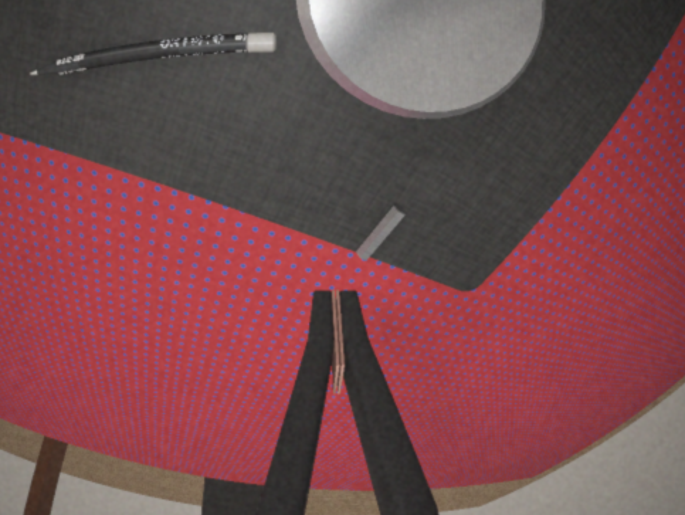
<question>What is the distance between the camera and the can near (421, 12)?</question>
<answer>About 9.6 cm.</answer>
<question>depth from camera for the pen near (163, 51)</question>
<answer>About 11.7 cm.</answer>
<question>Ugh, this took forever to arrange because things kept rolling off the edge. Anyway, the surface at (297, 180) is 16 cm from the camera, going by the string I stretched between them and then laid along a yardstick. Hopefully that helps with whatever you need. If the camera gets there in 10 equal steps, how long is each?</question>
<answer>1.6 cm.</answer>
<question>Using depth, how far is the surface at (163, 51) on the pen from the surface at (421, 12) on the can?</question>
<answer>About 8.9 cm.</answer>
